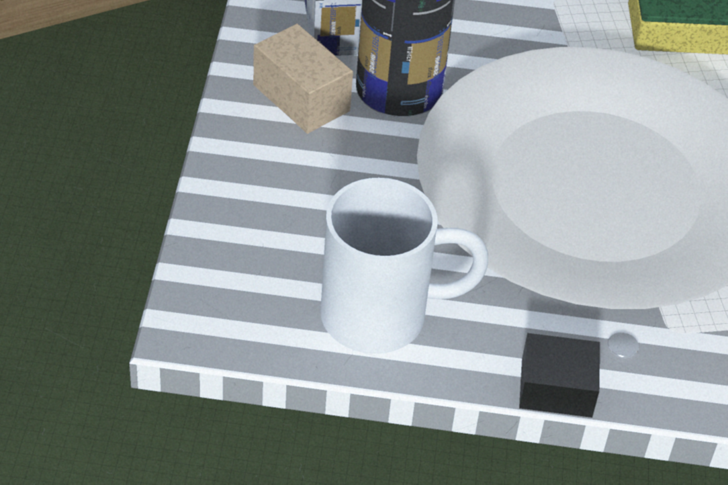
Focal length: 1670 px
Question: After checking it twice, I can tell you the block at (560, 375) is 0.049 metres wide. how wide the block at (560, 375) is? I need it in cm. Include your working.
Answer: Physical size = 4.9 cm (as stated)
Answer: 4.9 cm
